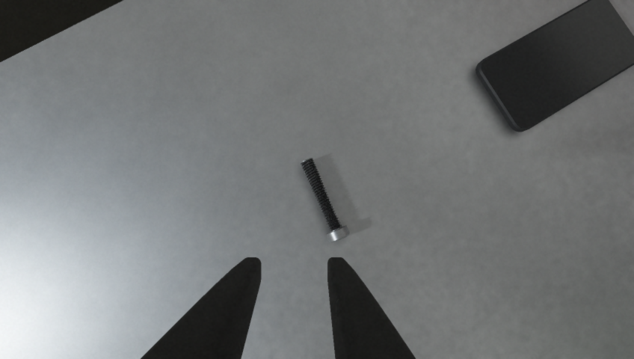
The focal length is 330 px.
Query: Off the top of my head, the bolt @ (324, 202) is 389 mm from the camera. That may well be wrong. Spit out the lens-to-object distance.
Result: 272 mm
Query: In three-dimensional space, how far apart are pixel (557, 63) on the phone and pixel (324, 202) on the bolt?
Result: 259 mm
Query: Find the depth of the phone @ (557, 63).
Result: 313 mm
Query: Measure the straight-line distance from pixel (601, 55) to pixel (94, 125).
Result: 469 mm
